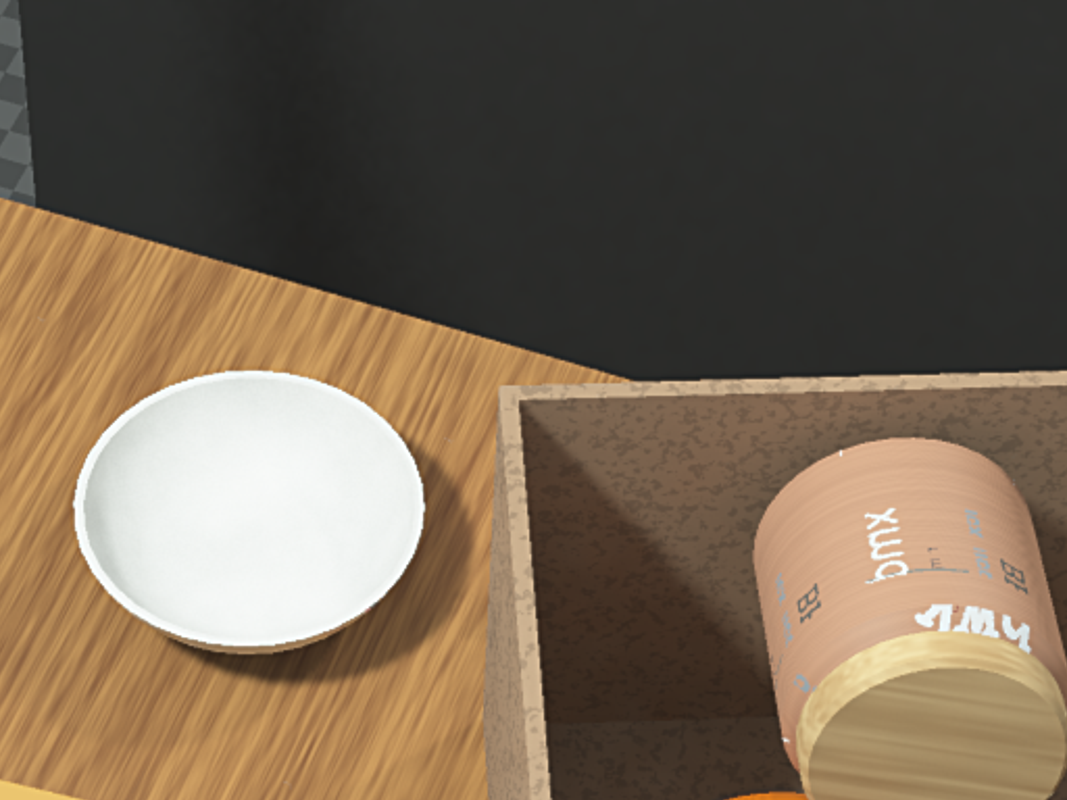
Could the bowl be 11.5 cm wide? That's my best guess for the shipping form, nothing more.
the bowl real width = 11.4 cm.
